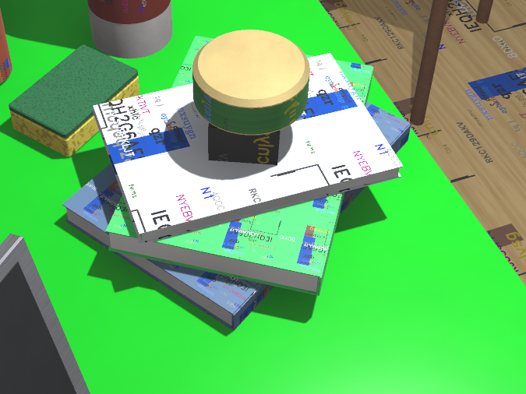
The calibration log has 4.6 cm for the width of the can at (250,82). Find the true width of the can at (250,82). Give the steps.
Real span = 4.6 cm (from the question)
No estimate is needed, so the answer is 4.6 cm.
